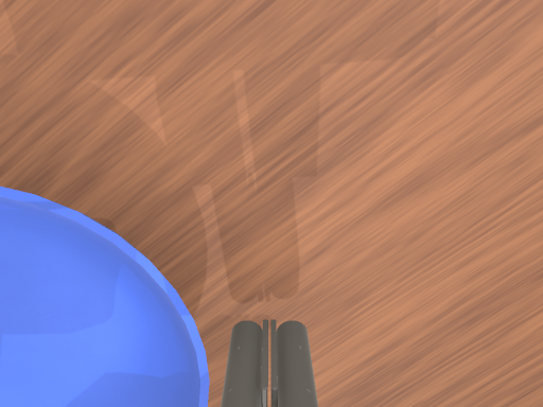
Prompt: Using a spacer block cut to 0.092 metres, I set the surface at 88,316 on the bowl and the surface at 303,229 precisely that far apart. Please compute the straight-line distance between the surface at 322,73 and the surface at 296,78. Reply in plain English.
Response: Straight-line distance, the surface at 322,73 to the surface at 296,78: 0.009 metres.

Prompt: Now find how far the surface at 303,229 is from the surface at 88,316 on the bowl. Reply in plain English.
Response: Going straight from the surface at 88,316 on the bowl to the surface at 303,229 covers 0.092 metres.

